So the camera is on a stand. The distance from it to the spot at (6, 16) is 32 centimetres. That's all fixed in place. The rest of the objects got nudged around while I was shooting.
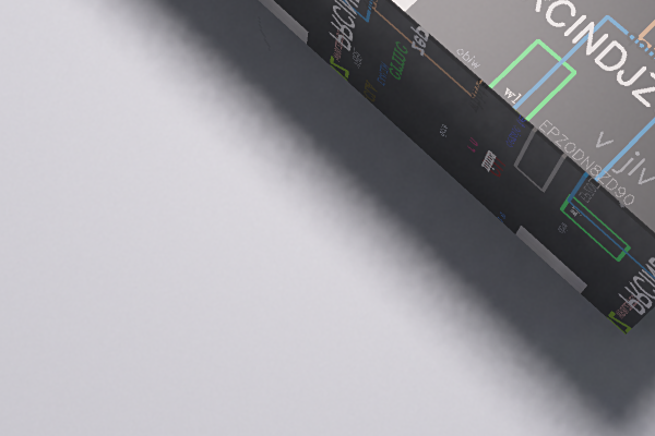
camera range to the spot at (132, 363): 29.9 centimetres.
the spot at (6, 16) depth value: 32 centimetres.
